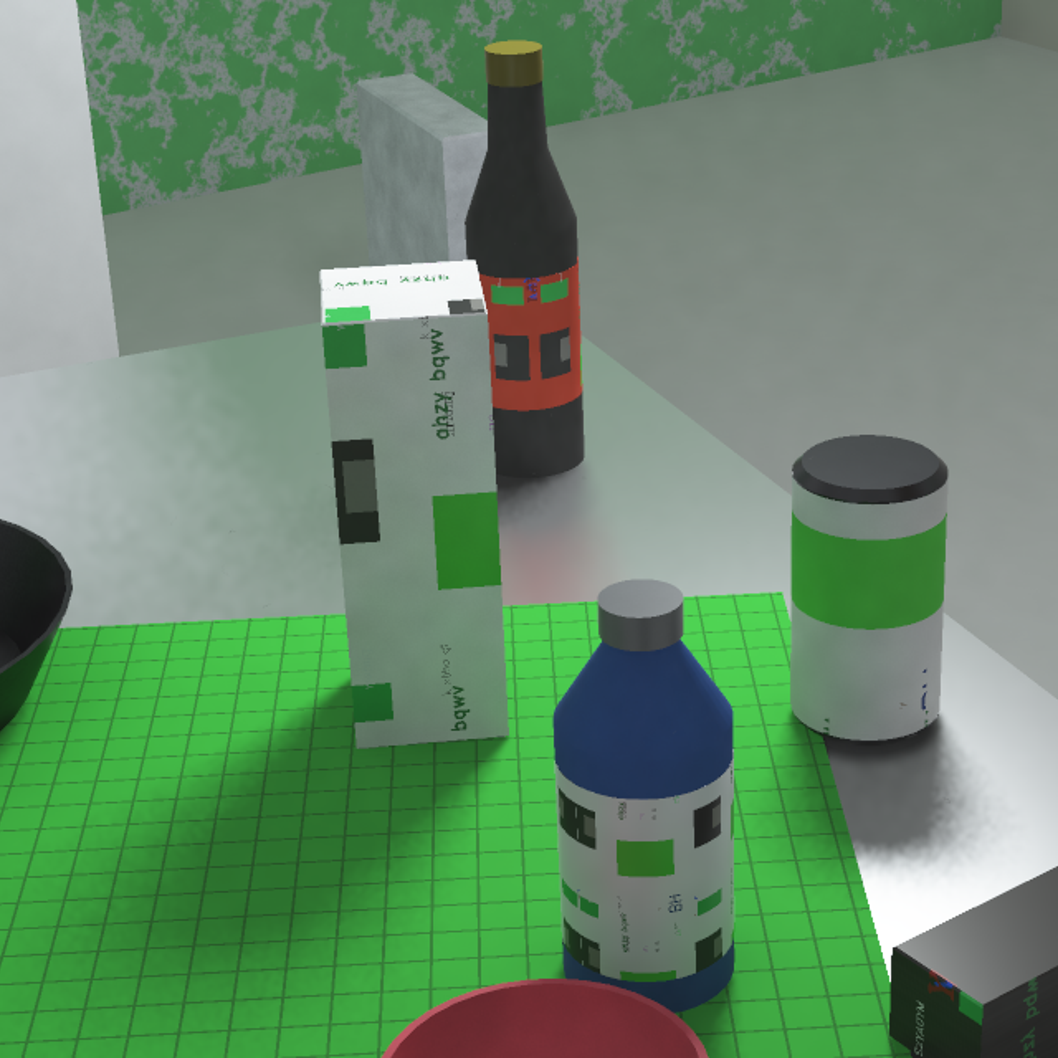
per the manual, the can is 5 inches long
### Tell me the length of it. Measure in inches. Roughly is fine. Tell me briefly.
The overall length of the can works out to 5 inches.

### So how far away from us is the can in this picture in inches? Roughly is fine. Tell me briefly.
The can sits 37 inches from the camera.

